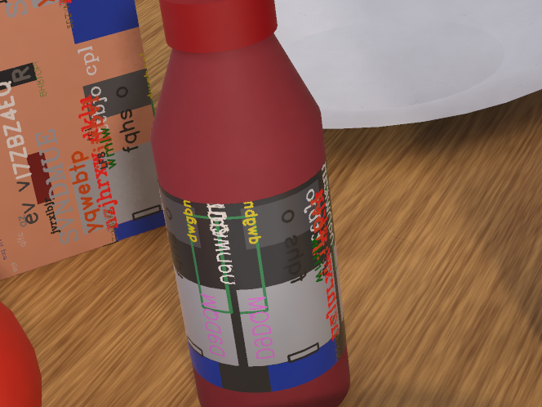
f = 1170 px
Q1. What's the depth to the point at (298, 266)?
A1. about 32.2 cm

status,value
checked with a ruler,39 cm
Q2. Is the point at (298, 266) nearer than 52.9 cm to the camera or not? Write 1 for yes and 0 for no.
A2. 1

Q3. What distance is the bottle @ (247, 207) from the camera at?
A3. about 37.5 cm

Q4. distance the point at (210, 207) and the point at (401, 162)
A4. about 23.7 cm

